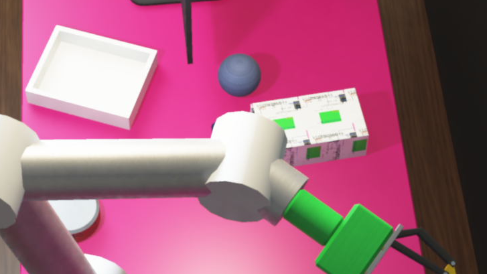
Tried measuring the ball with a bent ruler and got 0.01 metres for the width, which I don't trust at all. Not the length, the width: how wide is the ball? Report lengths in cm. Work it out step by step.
Distance ~ 217.6 cm
Edge pixels: (218, 75), (260, 75)
Size in pixels = 260 - 218 = 42 px
Focal length ~ 1430 px
True size = distance * size in pixels / focal length = 217.6 * 42 / 1430 = 6.4 cm
